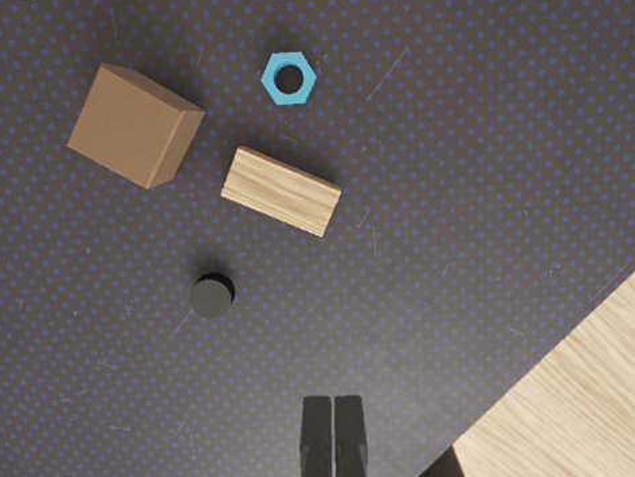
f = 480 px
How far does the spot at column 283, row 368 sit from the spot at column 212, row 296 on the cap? That's roughly 7 centimetres.
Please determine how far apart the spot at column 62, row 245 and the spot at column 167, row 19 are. They're about 15 centimetres apart.
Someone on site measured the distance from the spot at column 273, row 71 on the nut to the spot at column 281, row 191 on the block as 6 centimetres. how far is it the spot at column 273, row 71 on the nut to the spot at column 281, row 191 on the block It's 6 centimetres, as stated.
